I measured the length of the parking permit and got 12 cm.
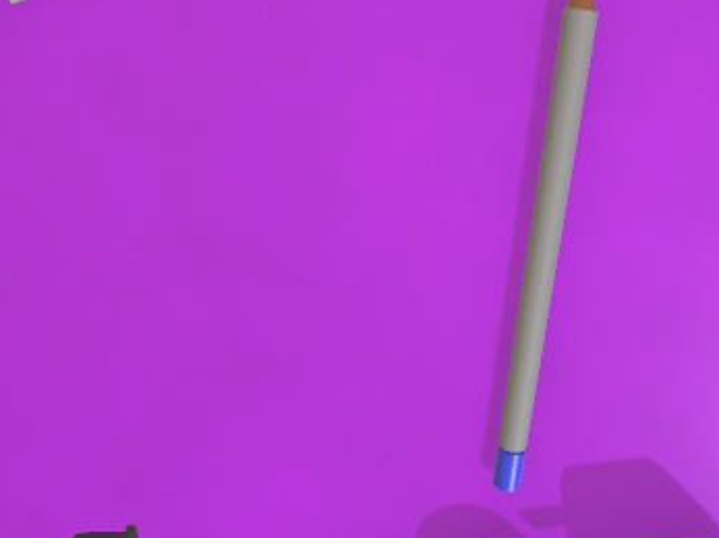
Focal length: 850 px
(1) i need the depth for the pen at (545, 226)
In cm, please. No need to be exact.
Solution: around 18 cm
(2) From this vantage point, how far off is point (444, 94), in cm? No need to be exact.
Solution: around 19 cm
